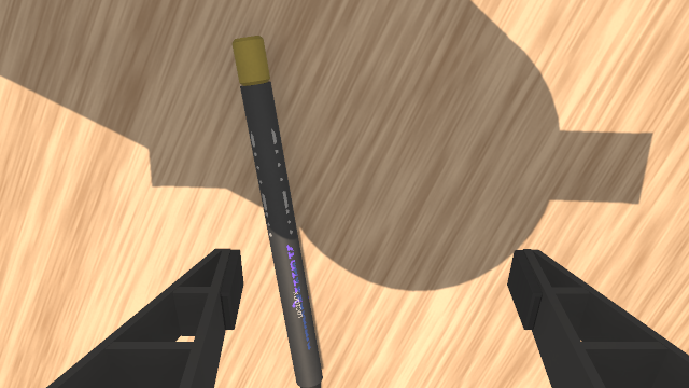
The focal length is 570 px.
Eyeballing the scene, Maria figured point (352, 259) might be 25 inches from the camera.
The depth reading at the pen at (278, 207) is 6.9 inches.
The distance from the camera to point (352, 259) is 7.4 inches.
